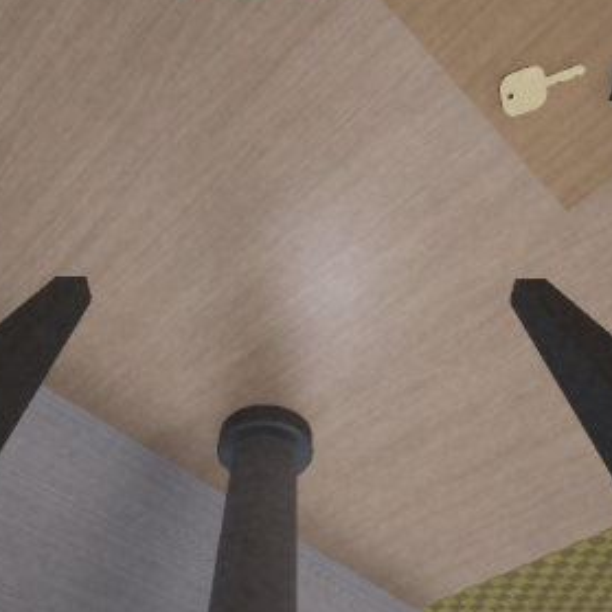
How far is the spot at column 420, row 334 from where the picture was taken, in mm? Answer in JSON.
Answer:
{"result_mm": 382}
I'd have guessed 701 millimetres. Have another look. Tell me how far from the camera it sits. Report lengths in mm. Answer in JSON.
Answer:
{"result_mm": 382}
